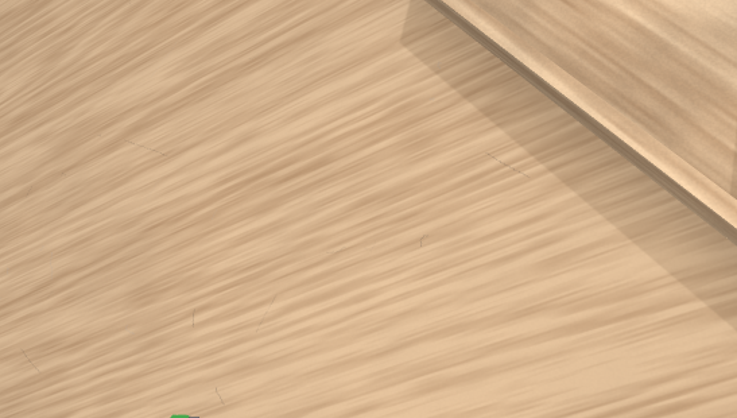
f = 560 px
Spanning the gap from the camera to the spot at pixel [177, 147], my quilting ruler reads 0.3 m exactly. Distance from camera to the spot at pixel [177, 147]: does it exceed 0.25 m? Yep
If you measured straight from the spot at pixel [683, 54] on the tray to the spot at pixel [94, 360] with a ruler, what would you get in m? 0.309 m
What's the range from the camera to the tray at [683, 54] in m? 0.234 m
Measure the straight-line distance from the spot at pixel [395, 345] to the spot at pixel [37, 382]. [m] 0.203 m
